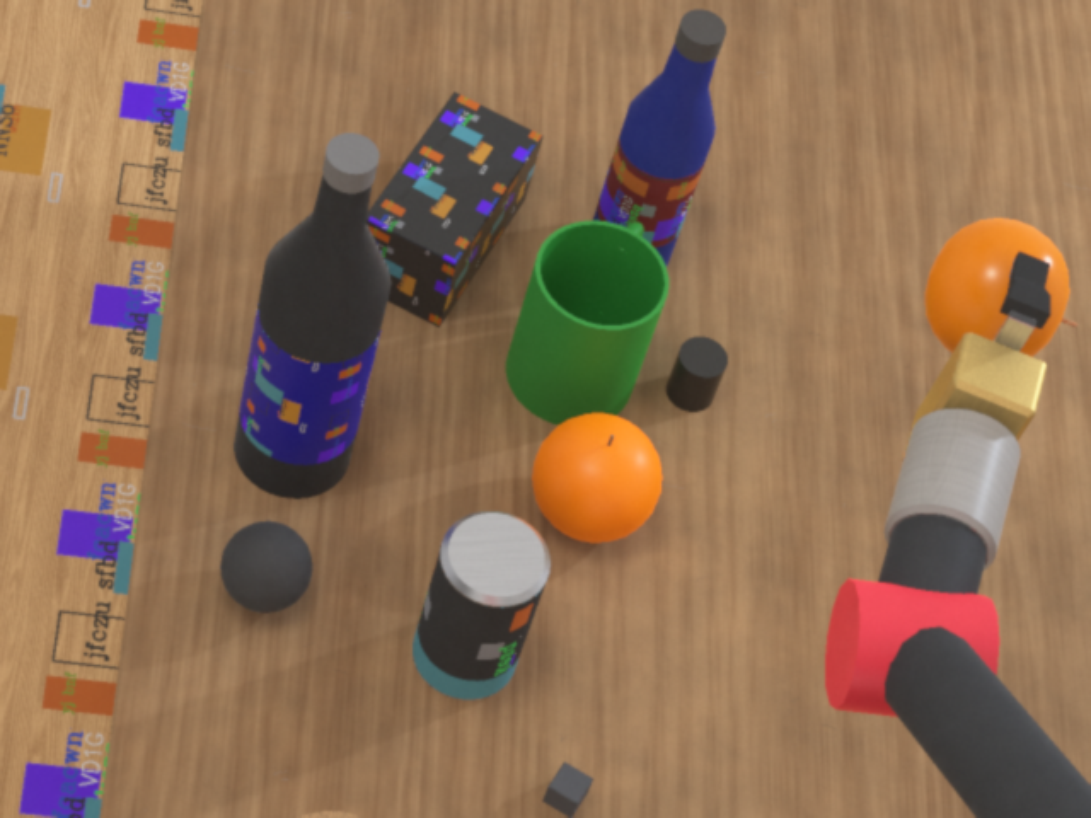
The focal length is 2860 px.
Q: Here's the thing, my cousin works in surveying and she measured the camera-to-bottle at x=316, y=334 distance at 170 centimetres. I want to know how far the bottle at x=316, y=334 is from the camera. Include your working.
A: Depth ≈ 170.0 cm (given)
There's nothing to calculate: the depth is 170.0 cm.
